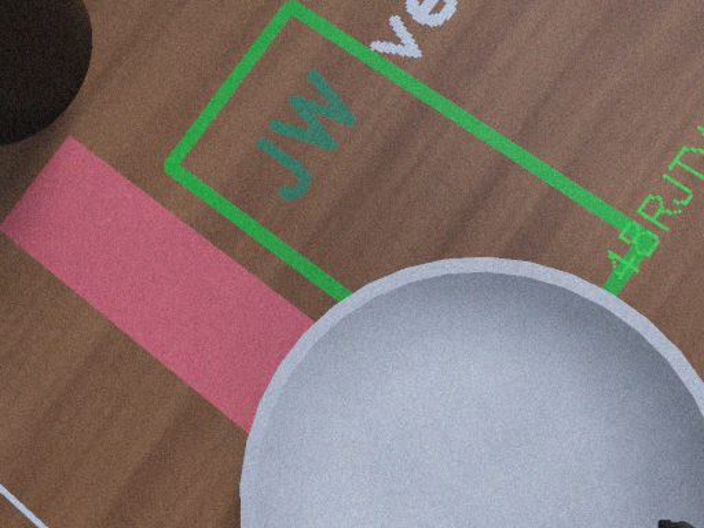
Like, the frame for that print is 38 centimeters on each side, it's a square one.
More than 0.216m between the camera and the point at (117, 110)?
nope
